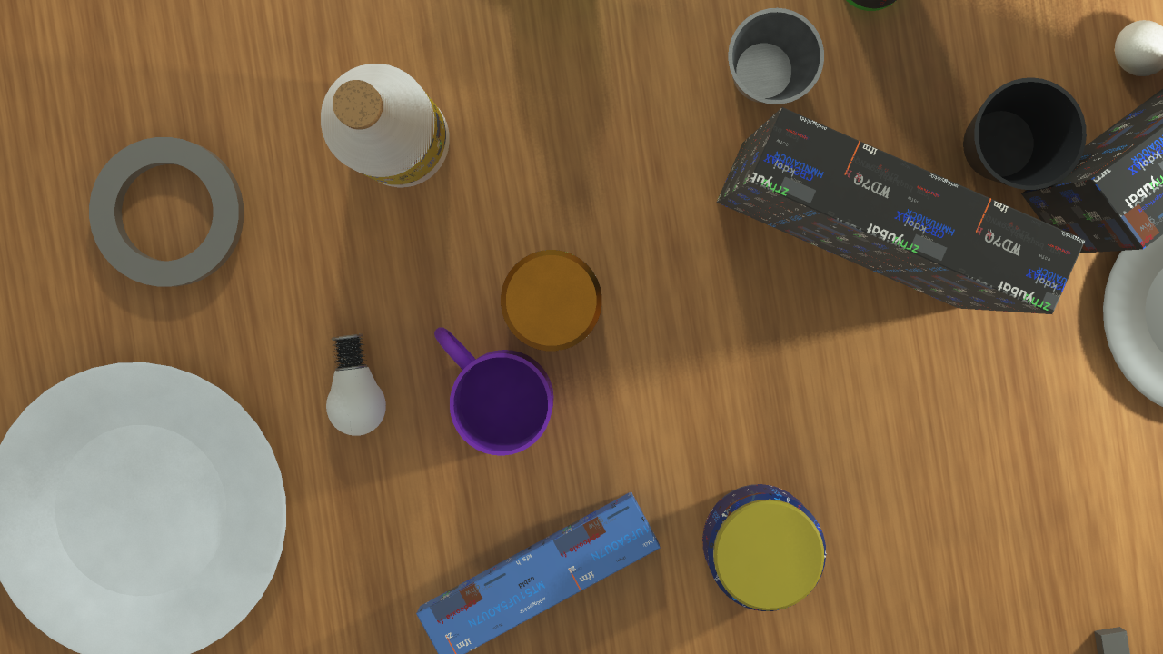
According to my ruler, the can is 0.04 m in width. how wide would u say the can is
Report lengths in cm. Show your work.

Real size ≈ 4.0 cm (from the question)
No estimate is needed, so the answer is 4.0 cm.
